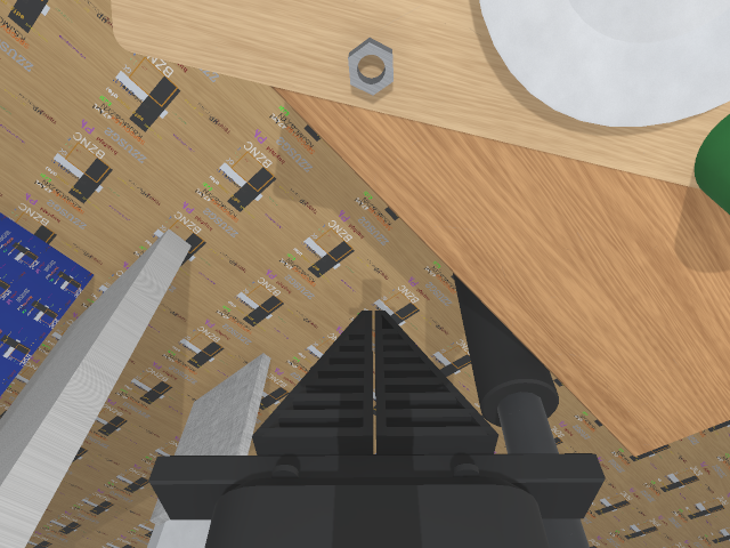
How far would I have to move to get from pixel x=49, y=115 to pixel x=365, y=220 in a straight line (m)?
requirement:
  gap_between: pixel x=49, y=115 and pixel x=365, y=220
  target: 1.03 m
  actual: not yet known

0.83 m

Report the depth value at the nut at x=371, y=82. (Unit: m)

0.37 m

